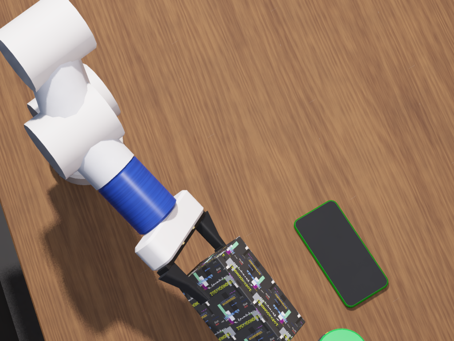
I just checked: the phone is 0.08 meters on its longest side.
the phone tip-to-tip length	0.08 meters
